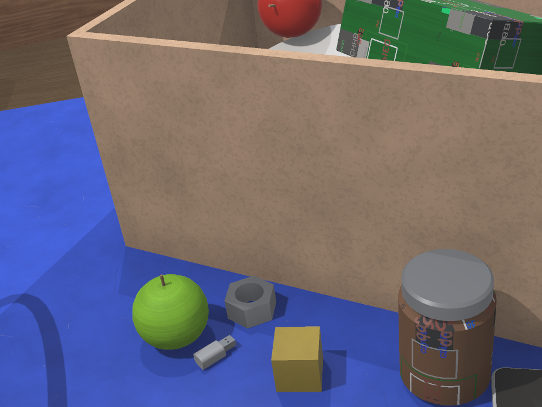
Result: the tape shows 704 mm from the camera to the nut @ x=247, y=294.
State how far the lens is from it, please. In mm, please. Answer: 704 mm
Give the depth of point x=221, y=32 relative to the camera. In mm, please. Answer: 881 mm
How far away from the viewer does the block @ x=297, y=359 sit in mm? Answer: 591 mm
